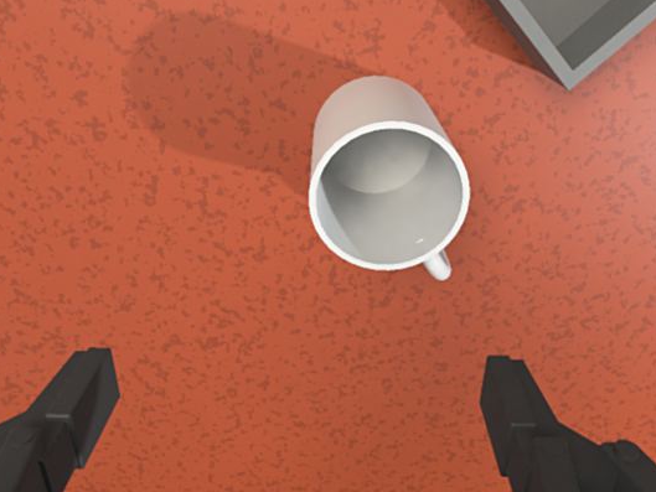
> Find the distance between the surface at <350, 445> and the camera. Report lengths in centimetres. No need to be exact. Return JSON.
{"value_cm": 50}
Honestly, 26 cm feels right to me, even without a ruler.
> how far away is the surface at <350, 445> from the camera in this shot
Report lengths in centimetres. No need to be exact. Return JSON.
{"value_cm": 50}
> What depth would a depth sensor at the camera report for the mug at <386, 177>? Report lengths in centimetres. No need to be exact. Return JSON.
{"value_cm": 38}
